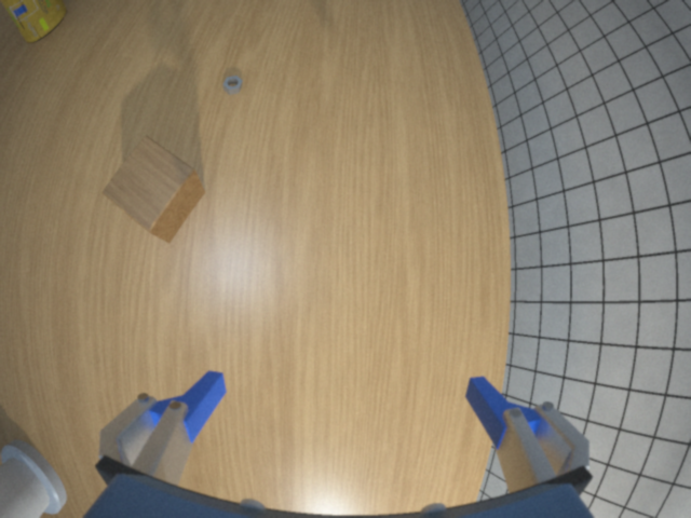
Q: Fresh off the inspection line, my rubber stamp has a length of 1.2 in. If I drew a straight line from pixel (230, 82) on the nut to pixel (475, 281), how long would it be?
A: 12.4 in.
